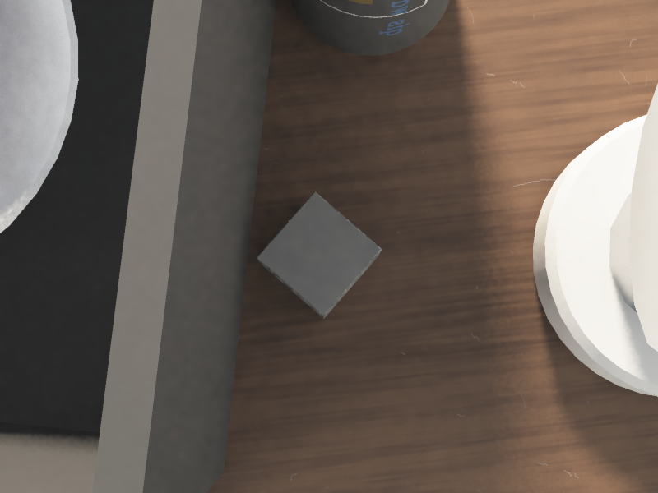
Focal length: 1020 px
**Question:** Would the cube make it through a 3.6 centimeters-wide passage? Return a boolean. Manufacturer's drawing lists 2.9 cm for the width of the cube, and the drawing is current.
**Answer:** true

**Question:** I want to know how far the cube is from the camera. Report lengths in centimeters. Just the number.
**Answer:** 33

